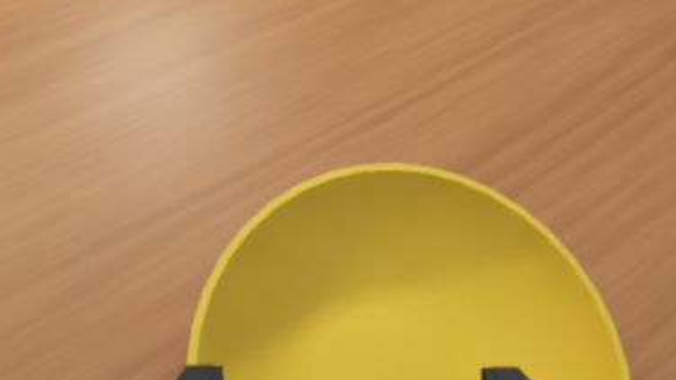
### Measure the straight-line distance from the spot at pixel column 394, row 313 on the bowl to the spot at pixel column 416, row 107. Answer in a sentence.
The Euclidean distance from the spot at pixel column 394, row 313 on the bowl to the spot at pixel column 416, row 107 measures 114 mm.

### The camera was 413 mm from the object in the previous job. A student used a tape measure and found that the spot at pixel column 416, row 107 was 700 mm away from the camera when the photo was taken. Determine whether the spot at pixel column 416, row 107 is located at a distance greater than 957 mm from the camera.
no

